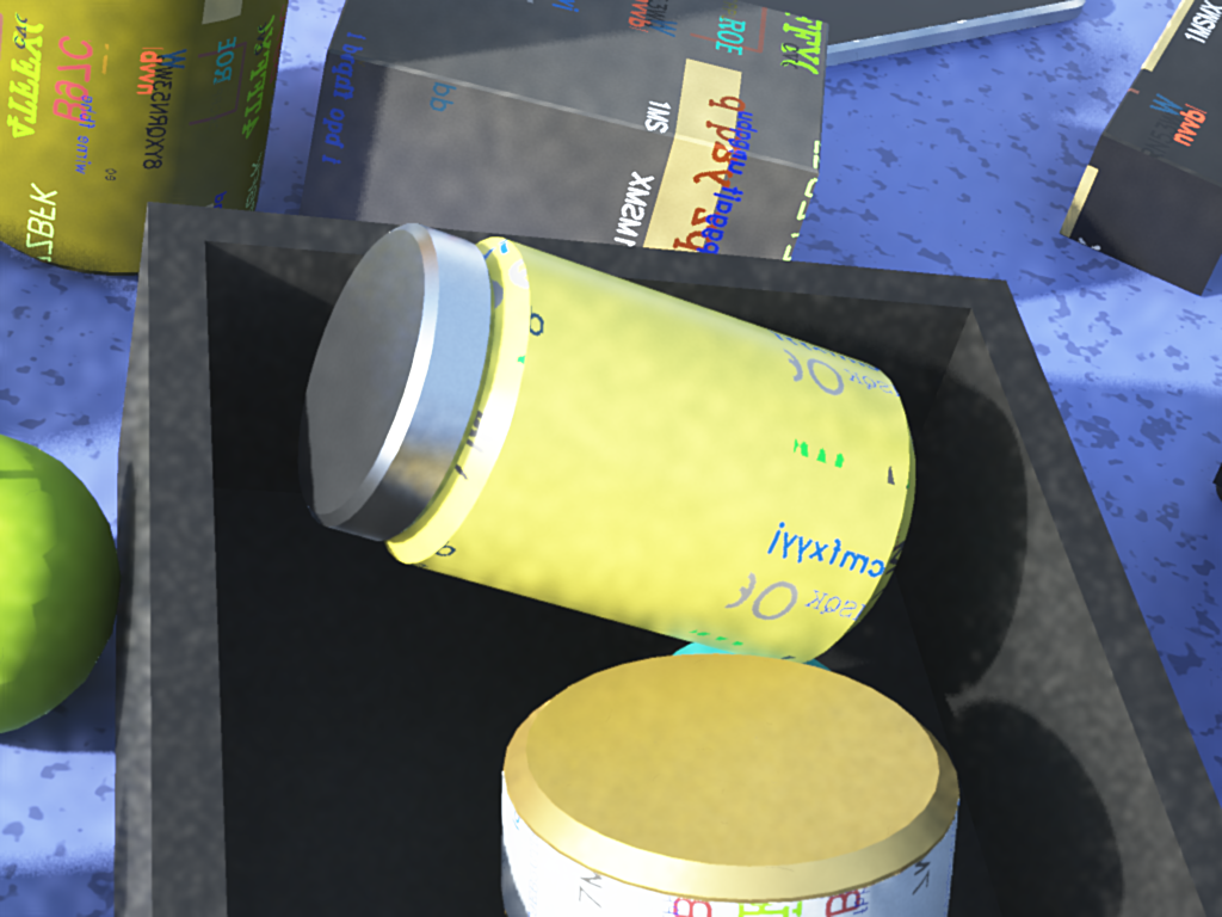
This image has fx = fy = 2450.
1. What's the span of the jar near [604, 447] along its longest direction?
0.127 metres
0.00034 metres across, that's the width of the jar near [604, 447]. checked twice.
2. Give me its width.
0.00034 metres can't be right. It looks like about 0.066 metres.
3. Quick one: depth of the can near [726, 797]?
0.442 metres
